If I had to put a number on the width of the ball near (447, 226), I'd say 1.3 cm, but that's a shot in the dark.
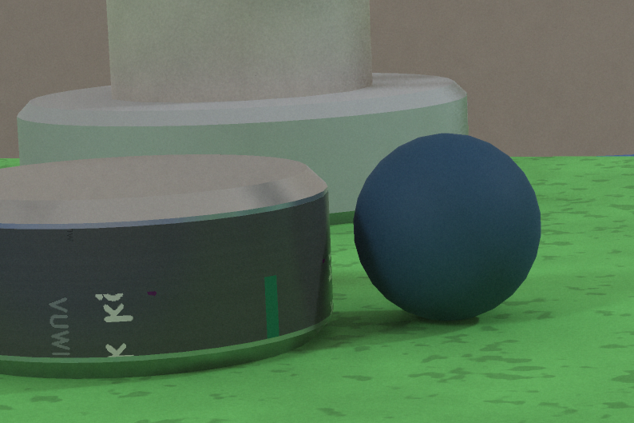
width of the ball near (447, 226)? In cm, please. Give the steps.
Depth ≈ 45.1 cm
Edges: (354, 226), (540, 226)
Apparent size = 540 - 354 = 186 px
Focal length ≈ 2150 px
True size = depth * apparent size / focal length = 45.1 * 186 / 2150 = 3.9 cm
